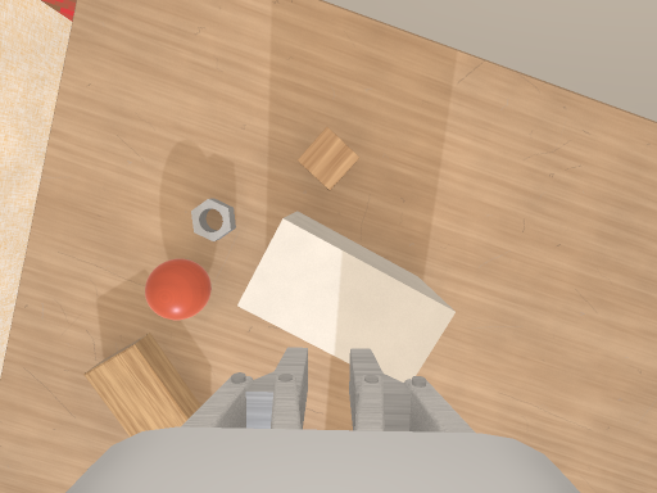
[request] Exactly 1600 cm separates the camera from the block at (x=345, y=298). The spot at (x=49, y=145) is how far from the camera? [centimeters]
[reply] 24 cm
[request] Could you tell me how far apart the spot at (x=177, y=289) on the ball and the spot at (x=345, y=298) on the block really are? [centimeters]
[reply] 11.1 cm
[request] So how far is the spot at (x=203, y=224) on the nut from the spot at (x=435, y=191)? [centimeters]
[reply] 16.6 cm
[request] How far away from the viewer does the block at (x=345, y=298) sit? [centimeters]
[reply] I think there's been a mix-up: it looks like 17.6 cm, not 1600 cm.
